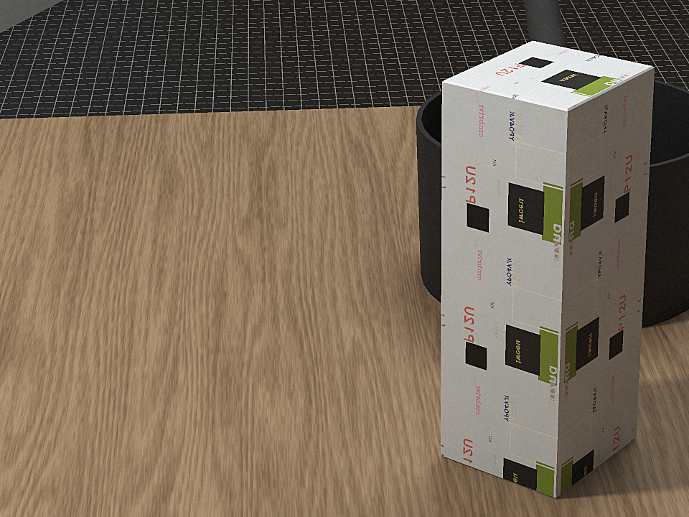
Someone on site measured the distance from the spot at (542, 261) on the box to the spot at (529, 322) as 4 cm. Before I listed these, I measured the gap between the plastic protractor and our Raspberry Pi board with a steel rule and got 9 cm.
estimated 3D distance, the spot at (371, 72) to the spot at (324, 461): 394 cm
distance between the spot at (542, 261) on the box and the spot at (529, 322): 4 cm
